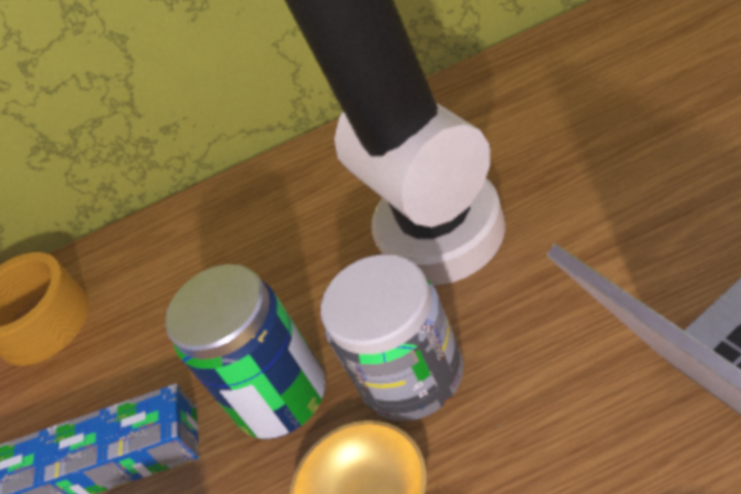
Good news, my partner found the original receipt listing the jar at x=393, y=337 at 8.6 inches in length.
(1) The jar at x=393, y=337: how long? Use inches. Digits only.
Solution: 8.6
